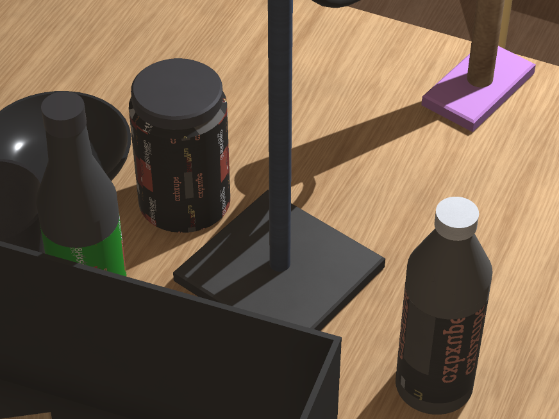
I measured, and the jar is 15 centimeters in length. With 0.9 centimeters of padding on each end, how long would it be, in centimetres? 16.8 centimeters
